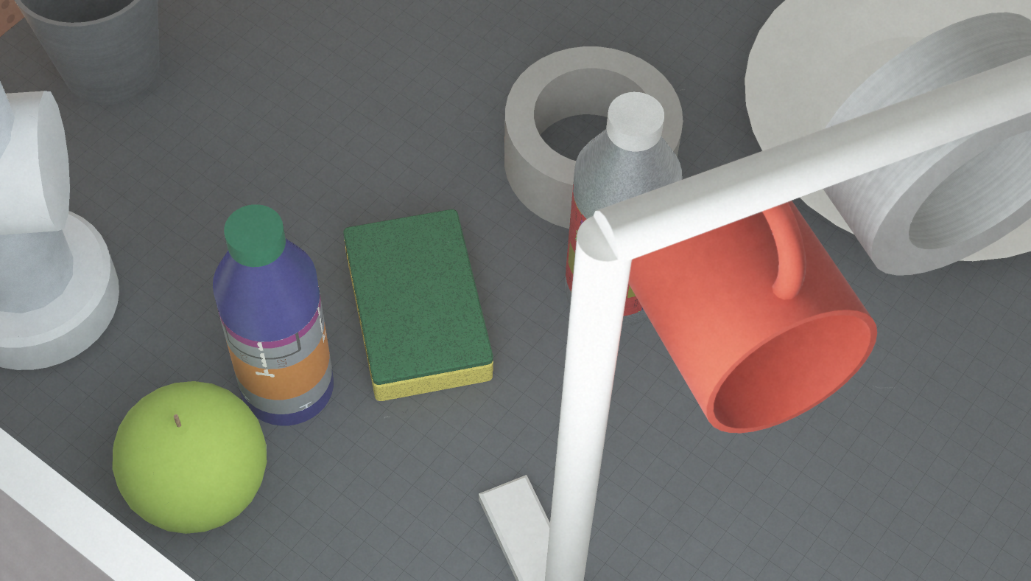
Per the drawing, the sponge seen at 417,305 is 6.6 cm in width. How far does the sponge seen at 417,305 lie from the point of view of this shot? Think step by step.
Real span = 6.6 cm (as stated)
Endpoints: (359, 315), (477, 292)
Apparent span = sqrt((477 - 359)**2 + (315 - 292)**2) = 120 px
Focal length ~ 1600 px
Distance = focal length * real span / apparent span = 1600 * 6.6 / 120 = 88.0 cm
